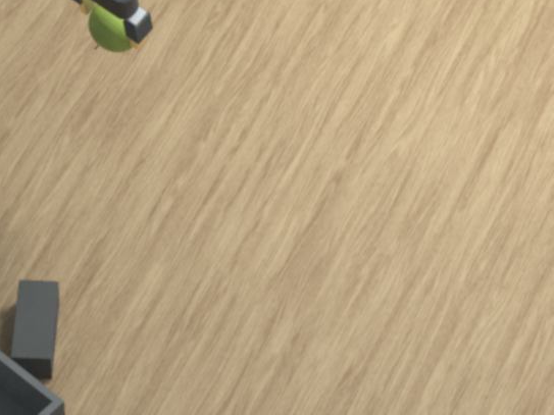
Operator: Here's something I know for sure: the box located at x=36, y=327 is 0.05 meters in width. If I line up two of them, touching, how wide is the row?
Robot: 0.1 meters
